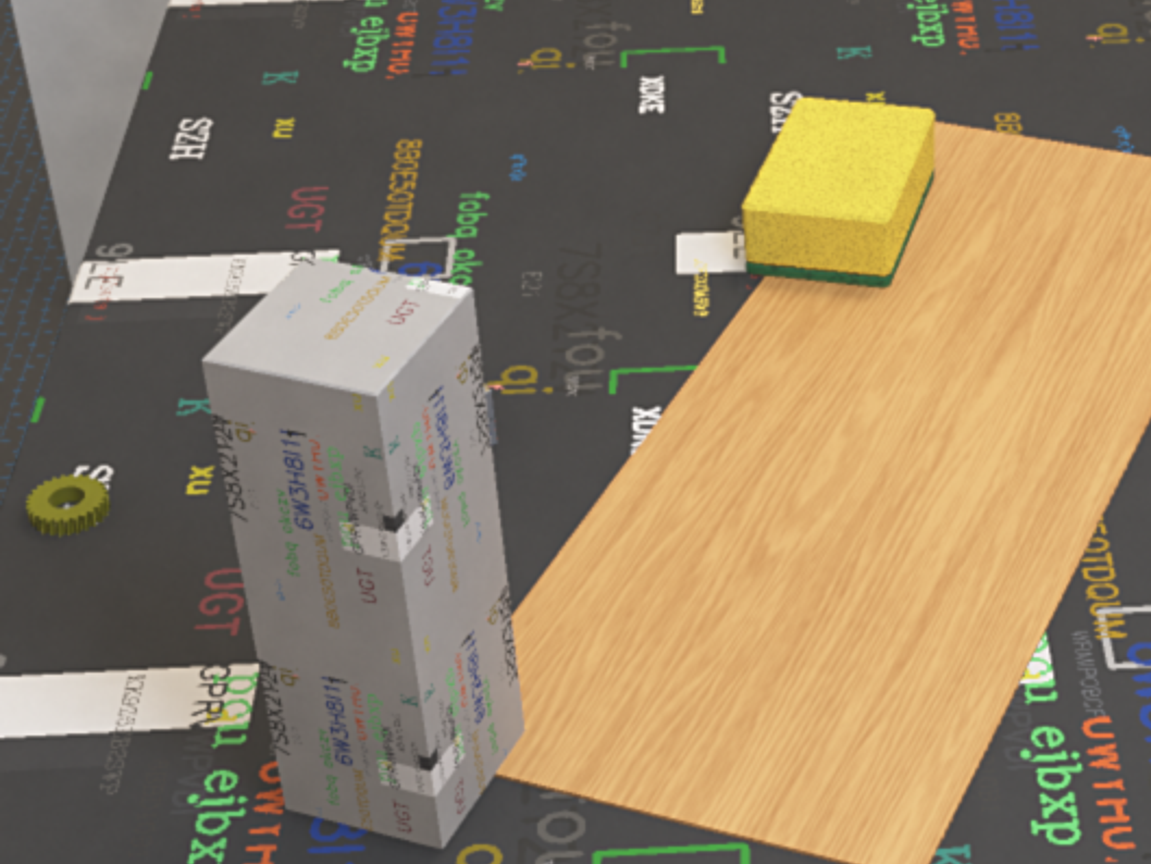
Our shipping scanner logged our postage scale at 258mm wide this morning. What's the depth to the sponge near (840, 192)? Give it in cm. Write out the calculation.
Physical size ~ 8.4 cm
Edges: (754, 182), (922, 200)
Size in pixels = sqrt((922 - 754)**2 + (200 - 182)**2) = 169 px
Focal length ~ 2770 px
Distance = focal length * physical size / size in pixels = 2770 * 8.4 / 169 = 137.7 cm
